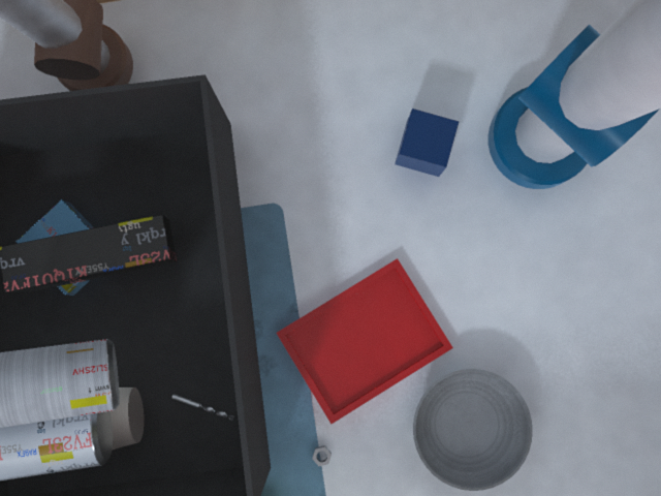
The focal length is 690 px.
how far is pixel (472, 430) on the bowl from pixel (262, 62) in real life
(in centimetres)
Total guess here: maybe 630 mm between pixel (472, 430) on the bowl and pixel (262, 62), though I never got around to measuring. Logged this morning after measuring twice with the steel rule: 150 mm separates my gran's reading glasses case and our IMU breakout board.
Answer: 49.3 cm.
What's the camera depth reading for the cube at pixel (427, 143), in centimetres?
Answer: 75.9 cm.
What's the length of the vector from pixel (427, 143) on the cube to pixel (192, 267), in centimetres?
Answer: 30.1 cm.
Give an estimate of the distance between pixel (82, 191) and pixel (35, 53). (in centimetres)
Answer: 16.4 cm.
